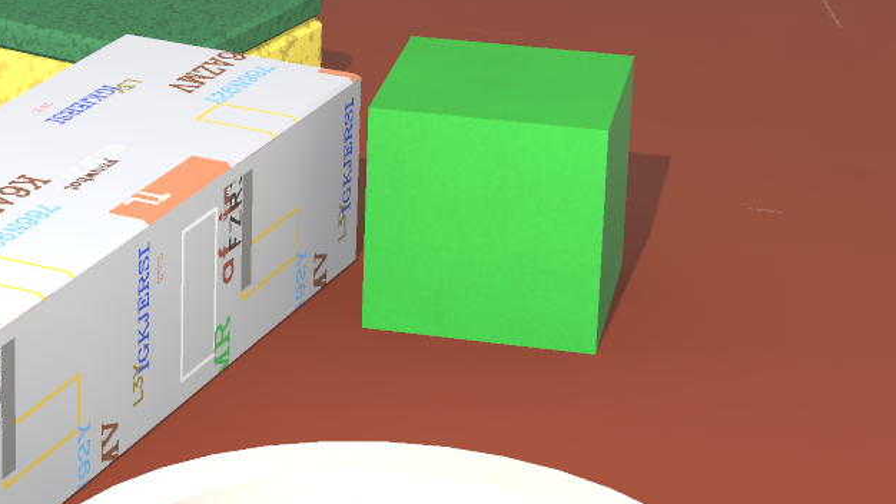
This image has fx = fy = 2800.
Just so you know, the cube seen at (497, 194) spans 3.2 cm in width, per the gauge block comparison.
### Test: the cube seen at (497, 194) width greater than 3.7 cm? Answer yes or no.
No

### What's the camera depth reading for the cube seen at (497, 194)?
33.5 cm

